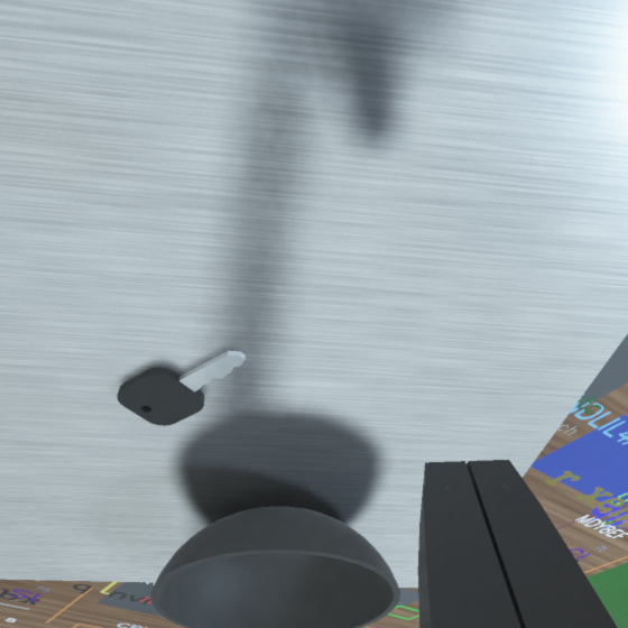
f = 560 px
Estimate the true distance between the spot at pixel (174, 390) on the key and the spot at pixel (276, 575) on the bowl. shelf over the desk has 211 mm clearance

It comes to 155 mm.

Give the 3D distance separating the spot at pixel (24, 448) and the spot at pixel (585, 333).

Roughly 213 mm in a straight line.

